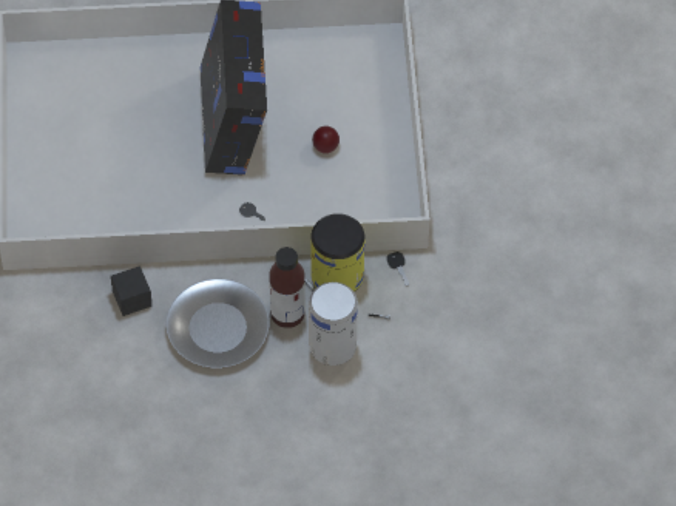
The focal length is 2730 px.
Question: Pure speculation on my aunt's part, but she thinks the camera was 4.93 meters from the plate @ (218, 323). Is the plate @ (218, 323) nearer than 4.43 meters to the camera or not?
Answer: yes

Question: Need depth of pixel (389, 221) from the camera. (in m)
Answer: approximately 3.8 meters

